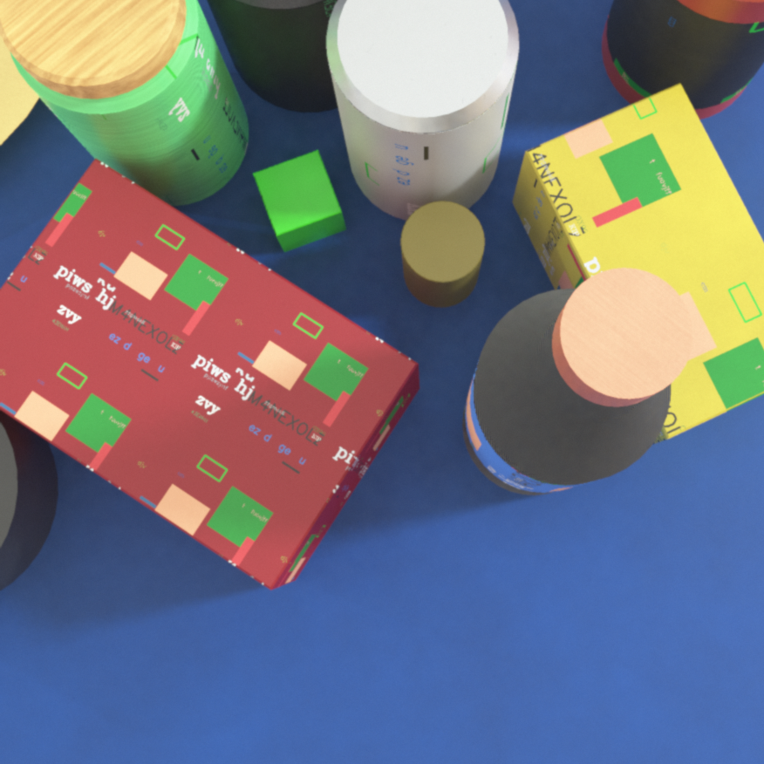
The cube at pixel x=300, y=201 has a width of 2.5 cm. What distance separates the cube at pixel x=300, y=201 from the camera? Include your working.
Actual size = 2.5 cm (from the question)
Edges: (267, 213), (332, 189)
Apparent size = sqrt((332 - 267)**2 + (213 - 189)**2) = 69 px
Focal length ~ 1130 px
Depth = focal length * actual size / apparent size = 1130 * 2.5 / 69 = 40.9 cm
